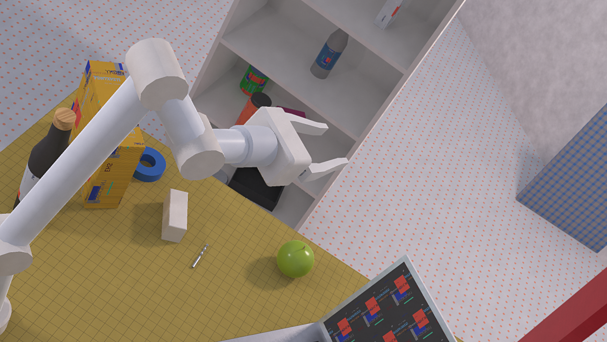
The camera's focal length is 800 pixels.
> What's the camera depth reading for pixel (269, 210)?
2852 mm
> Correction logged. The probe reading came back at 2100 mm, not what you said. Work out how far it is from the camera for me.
2100 mm
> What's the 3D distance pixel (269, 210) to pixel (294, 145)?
1347 mm
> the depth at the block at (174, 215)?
1019 mm
